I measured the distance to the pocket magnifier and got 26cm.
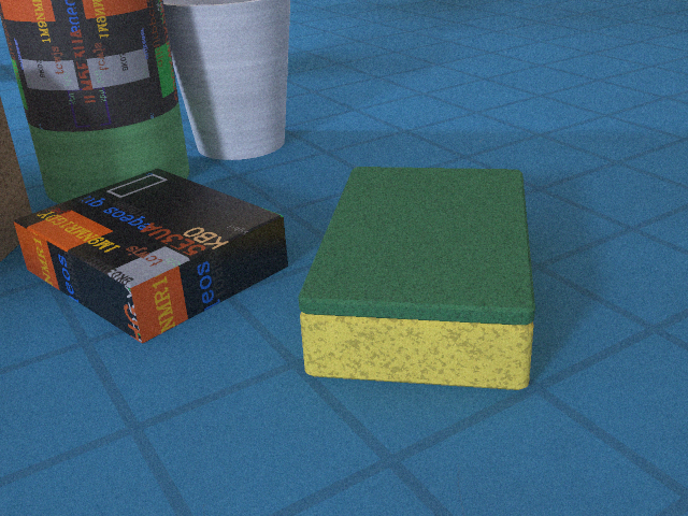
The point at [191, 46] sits 39.2cm from the camera.
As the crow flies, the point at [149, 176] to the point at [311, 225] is 7.7cm.
